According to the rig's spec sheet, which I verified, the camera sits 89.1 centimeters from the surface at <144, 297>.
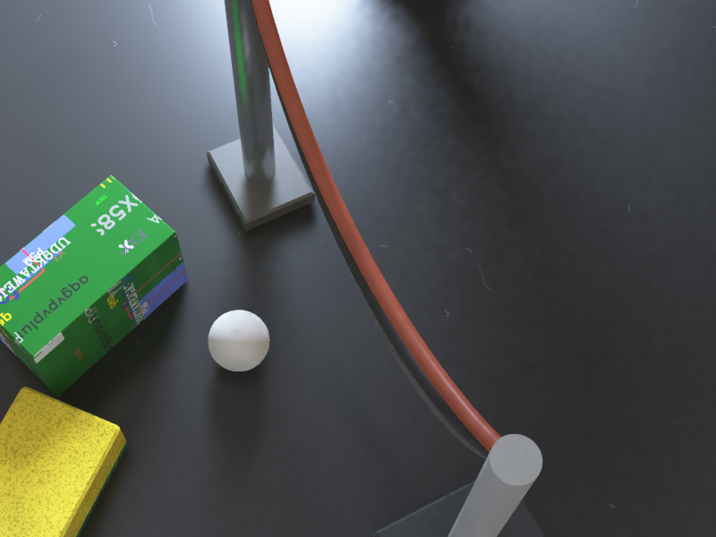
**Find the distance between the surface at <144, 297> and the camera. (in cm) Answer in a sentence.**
The camera is 89.1 centimeters from the surface at <144, 297>.

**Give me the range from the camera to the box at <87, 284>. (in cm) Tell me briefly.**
83.6 centimeters from the camera.

